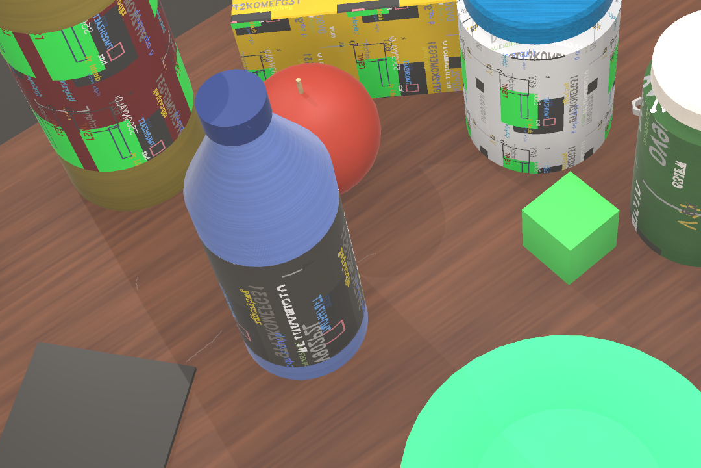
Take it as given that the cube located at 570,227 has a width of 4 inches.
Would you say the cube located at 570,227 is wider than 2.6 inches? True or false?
true
